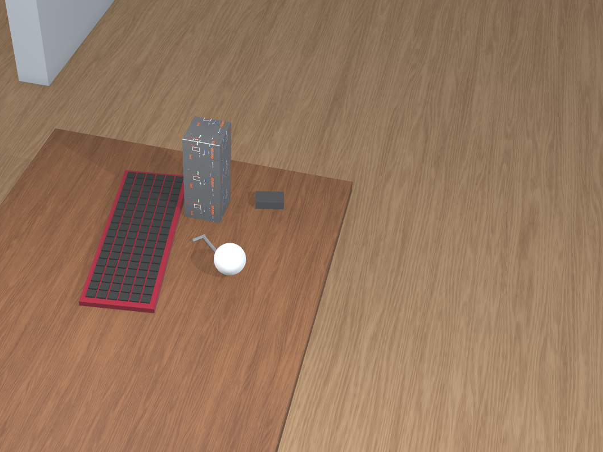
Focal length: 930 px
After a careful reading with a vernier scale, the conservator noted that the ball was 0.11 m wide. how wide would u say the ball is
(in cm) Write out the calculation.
Real span: about 11.0 cm (given)
No estimate is needed, so the answer is 11.0 cm.
